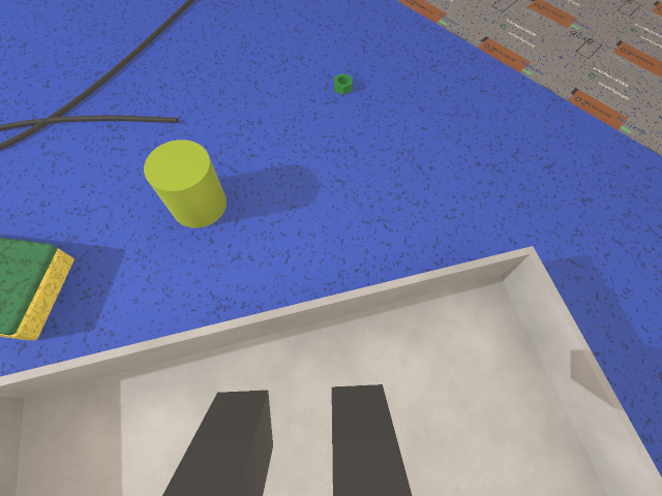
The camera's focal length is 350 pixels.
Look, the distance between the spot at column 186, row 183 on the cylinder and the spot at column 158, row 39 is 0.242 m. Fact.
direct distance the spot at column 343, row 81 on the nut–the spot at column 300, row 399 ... 0.299 m
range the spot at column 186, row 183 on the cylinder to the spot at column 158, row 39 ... 0.242 m
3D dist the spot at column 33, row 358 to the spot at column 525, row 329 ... 0.344 m
